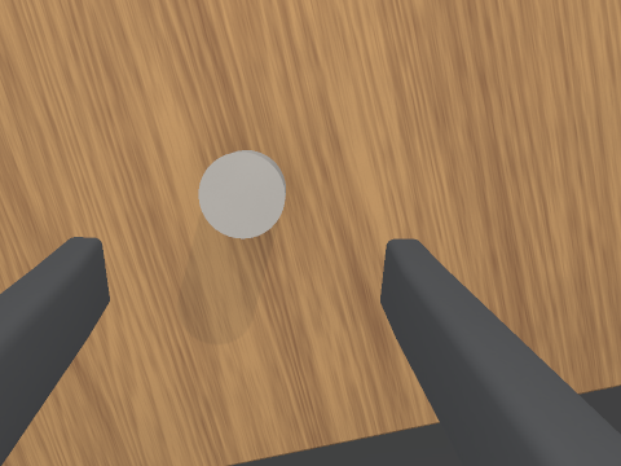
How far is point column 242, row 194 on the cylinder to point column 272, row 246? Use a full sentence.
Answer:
As the crow flies, point column 242, row 194 on the cylinder to point column 272, row 246 is 1.3 inches.
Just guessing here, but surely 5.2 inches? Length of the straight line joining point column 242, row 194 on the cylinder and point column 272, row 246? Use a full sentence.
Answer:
Going straight from point column 242, row 194 on the cylinder to point column 272, row 246 covers 1.3 inches.
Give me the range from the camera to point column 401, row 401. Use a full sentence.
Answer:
The camera is separated from point column 401, row 401 by 8.8 inches.
